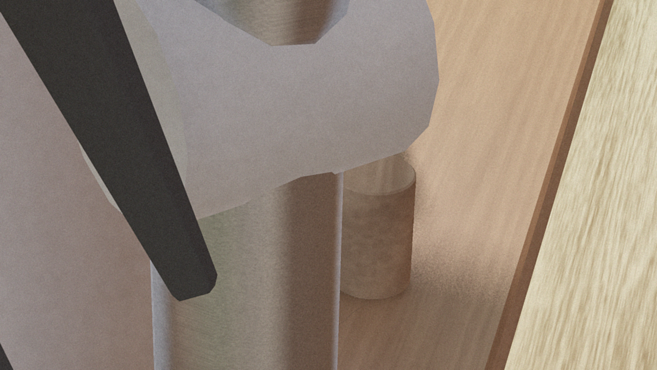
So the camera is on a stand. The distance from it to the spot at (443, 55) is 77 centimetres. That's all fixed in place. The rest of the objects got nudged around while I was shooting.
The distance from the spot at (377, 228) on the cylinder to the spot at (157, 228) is 27.5 centimetres.
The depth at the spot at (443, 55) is 77 centimetres.
